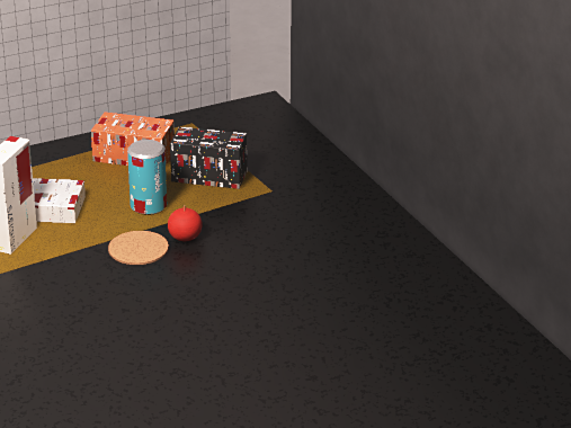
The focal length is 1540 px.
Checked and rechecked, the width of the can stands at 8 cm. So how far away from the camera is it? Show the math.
Real size ≈ 8.0 cm (your figure)
Opposite edges: (128, 178), (164, 176)
Apparent size = √((164 − 128)² + (178 − 176)²) = 36 px
Distance = focal length × real size ÷ apparent size = 1540 × 8.0 ÷ 36 = 342.2 cm
